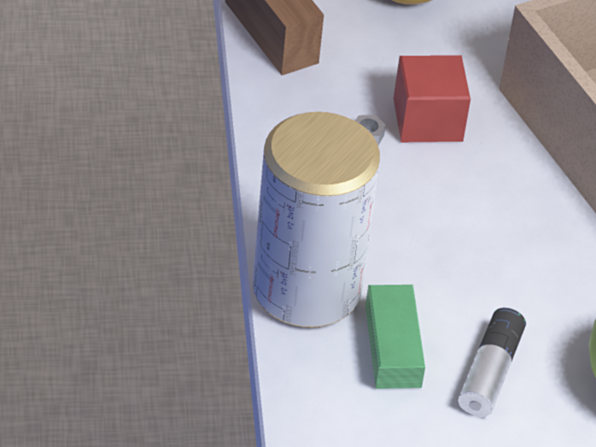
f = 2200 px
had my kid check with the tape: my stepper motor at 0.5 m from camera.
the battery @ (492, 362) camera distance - 1.3 m
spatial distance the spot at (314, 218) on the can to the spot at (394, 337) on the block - 0.1 m
